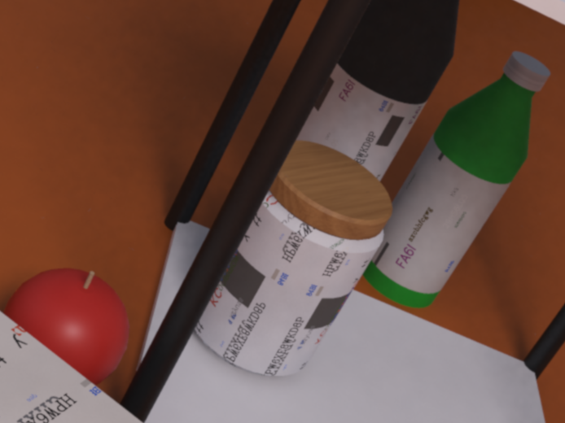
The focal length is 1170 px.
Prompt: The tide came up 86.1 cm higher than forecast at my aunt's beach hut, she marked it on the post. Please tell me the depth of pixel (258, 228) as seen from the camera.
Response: 67 cm.

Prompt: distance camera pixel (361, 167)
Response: 71.3 cm.

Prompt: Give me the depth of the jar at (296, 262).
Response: 66.4 cm.

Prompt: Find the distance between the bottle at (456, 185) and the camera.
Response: 82.1 cm.

